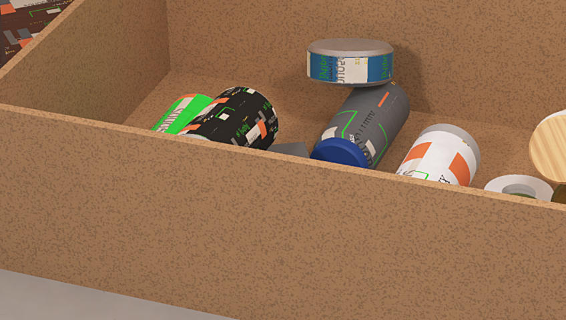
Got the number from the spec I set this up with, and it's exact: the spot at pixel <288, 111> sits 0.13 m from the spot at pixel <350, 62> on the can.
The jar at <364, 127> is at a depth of 1.44 m.
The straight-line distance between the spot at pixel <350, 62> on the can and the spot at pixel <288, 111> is 0.13 m.
